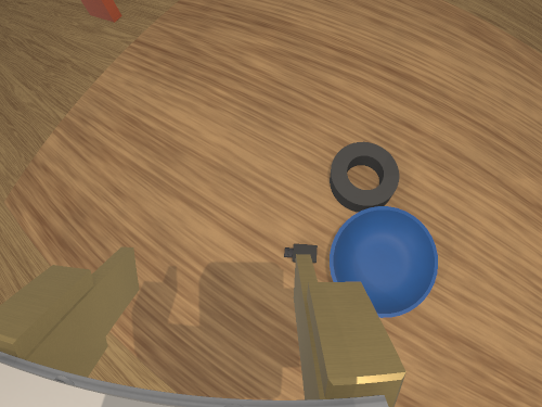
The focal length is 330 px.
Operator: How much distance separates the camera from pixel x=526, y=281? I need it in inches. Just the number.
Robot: 9.4
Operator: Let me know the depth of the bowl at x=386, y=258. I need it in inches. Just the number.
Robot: 10.2
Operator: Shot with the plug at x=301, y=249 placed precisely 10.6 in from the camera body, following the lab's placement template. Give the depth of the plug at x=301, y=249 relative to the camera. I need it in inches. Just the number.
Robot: 10.6
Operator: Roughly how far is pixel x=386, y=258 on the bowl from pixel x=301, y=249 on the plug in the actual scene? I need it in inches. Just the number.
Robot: 2.8
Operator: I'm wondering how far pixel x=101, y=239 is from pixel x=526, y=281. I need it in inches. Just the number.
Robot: 16.2
